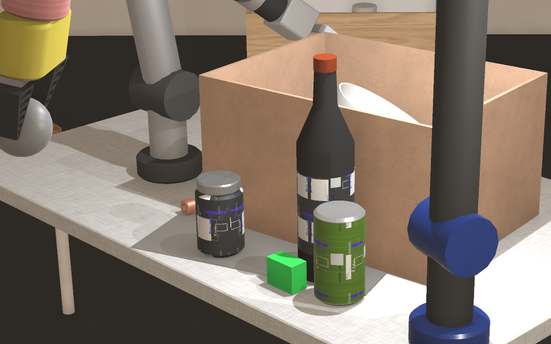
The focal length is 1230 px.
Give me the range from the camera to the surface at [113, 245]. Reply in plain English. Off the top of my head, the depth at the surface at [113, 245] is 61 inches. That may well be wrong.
Approximately 70.3 inches.
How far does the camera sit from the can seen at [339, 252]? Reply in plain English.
60.6 inches from the camera.
